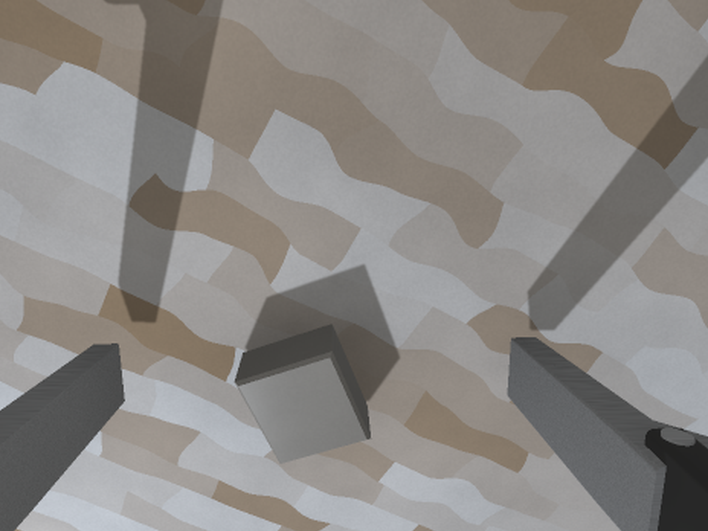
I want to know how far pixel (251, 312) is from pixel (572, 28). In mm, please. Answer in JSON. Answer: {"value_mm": 109}
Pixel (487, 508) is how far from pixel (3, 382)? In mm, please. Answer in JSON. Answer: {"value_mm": 171}
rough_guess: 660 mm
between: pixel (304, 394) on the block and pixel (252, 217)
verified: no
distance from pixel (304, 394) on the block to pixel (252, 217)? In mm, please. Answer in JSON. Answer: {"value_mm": 51}
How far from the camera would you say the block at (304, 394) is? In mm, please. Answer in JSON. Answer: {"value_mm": 131}
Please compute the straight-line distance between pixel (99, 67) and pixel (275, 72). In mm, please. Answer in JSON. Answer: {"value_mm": 42}
